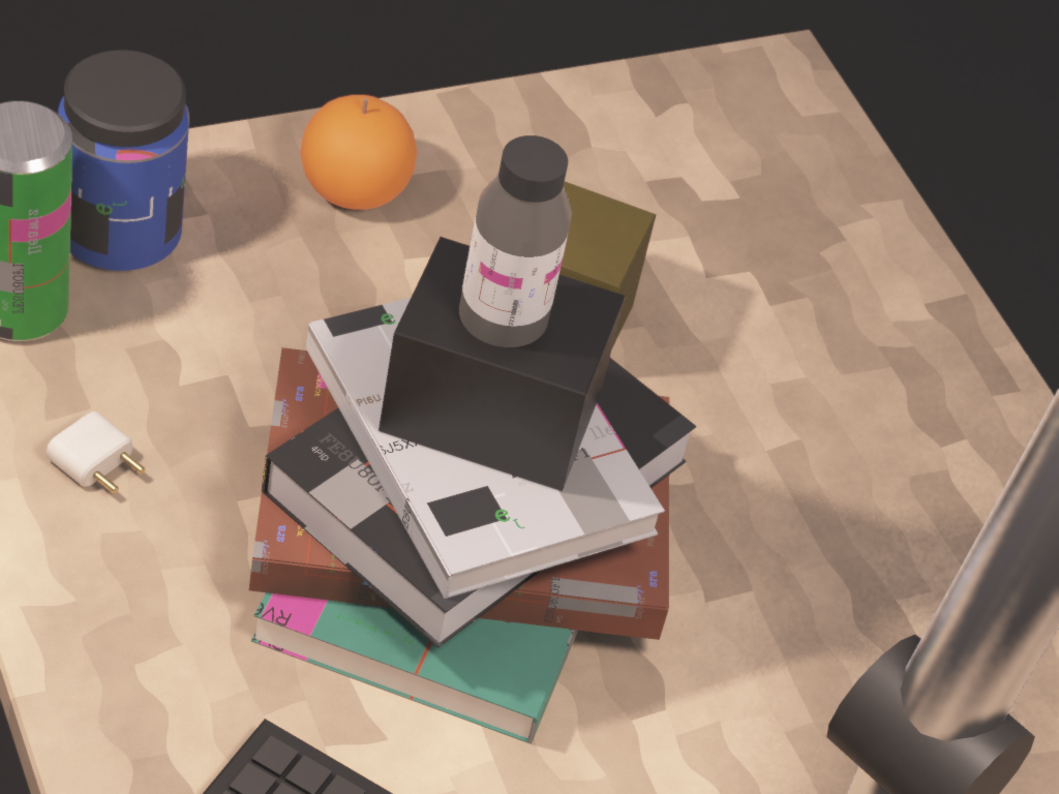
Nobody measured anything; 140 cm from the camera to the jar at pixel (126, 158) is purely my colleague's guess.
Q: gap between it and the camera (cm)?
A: 138.8 cm
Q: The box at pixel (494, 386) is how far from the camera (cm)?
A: 123.2 cm
